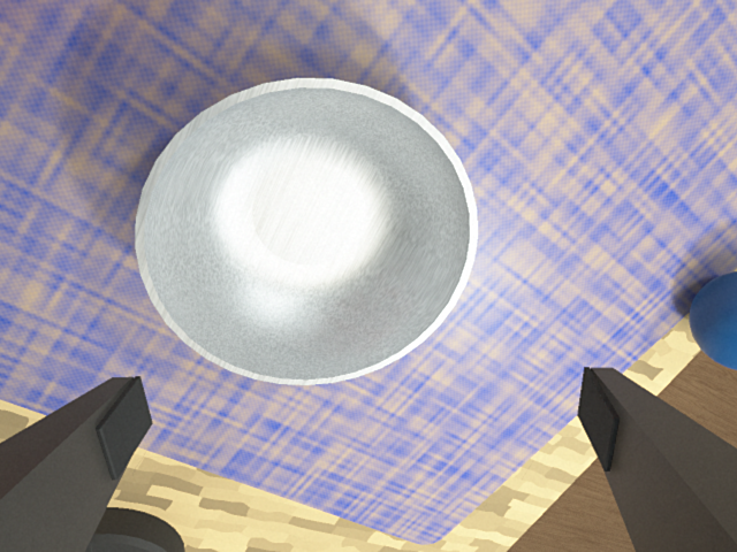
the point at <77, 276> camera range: 24.3 cm.
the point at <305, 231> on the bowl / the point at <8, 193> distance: 12 cm.
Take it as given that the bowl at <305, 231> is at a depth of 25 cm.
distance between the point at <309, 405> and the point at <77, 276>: 13.7 cm.
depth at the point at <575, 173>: 26.3 cm.
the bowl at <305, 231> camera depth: 25 cm.
